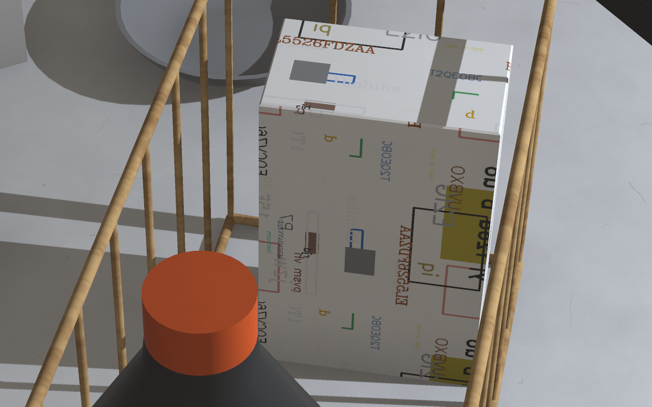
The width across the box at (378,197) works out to 100 millimetres.
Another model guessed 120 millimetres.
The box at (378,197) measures 100 millimetres across.
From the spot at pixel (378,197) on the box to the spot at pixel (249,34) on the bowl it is 274 millimetres.
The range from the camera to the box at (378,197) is 827 millimetres.
